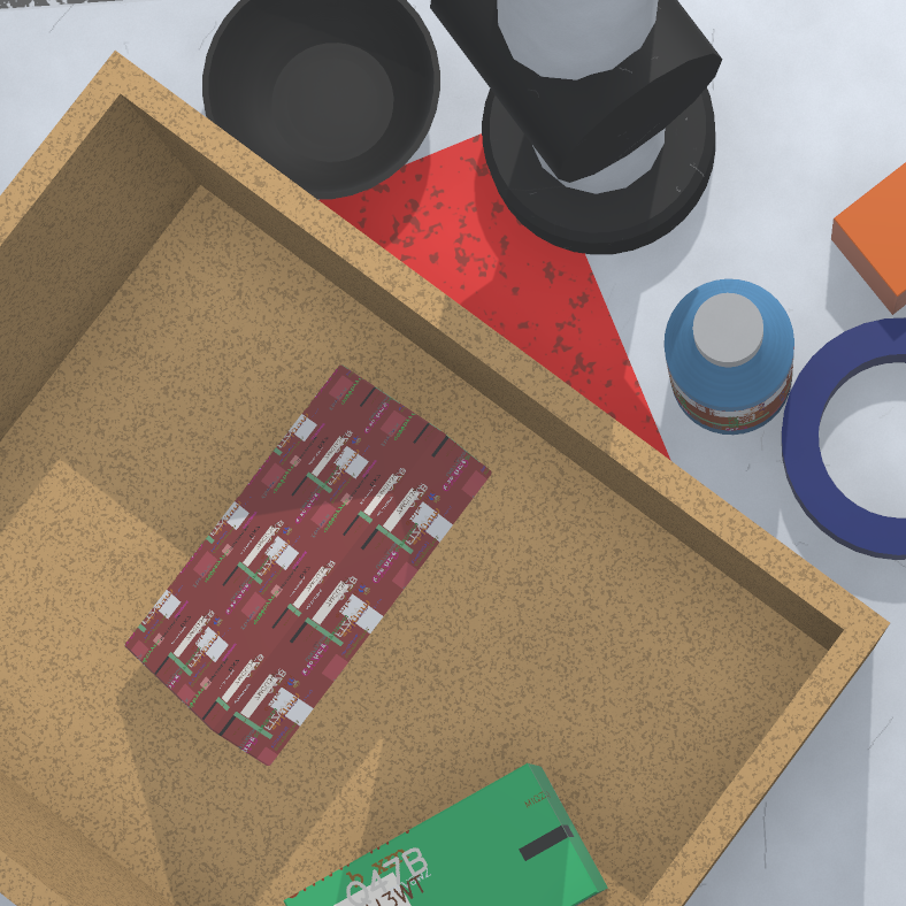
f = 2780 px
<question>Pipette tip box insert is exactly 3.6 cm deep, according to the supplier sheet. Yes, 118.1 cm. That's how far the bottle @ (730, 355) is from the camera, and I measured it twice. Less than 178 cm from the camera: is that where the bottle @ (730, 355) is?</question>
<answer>yes</answer>
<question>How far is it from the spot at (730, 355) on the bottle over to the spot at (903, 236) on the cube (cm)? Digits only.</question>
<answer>13</answer>
